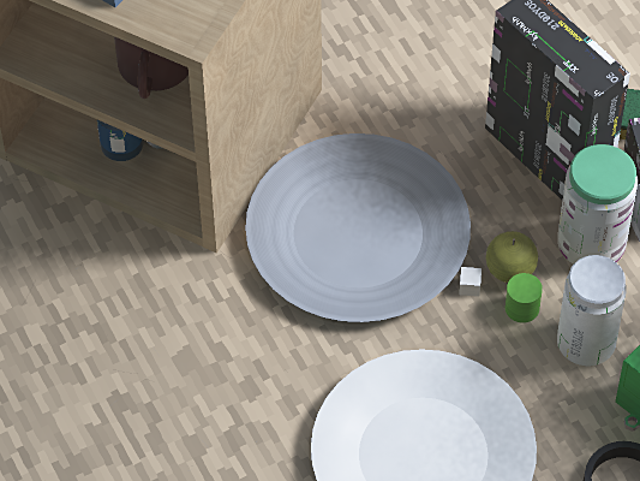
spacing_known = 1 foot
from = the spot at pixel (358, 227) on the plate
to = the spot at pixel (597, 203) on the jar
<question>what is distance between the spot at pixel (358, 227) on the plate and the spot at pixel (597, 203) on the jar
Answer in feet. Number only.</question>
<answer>1</answer>
